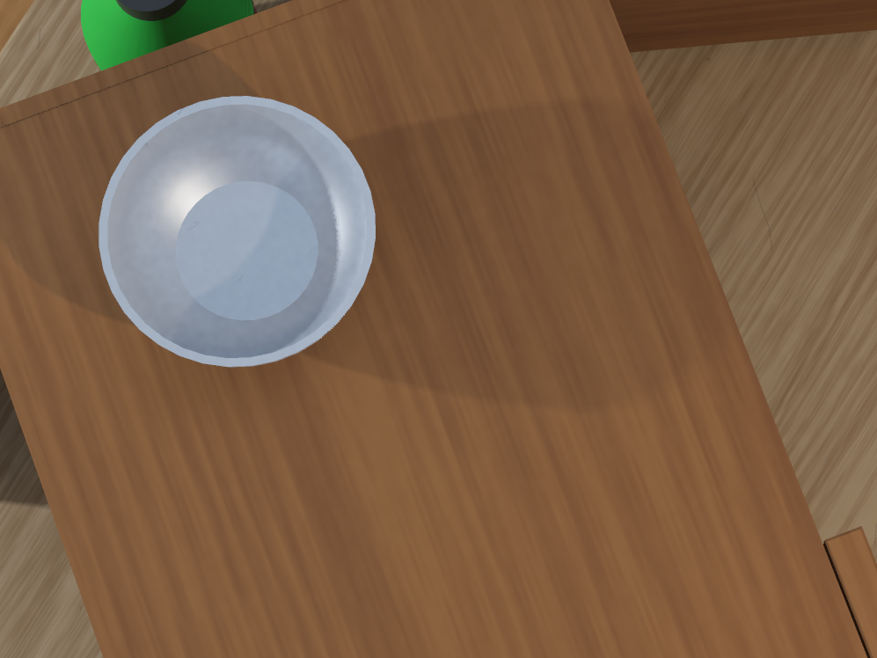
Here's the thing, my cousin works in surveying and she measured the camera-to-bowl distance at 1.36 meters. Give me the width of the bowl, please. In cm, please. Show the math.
Distance ≈ 136.0 cm (as stated)
Edges: (98, 231), (375, 231)
Apparent size = 375 - 98 = 277 px
Focal length ≈ 4250 px
Actual size = distance × apparent size / focal length = 136.0 × 277 / 4250 = 8.9 cm
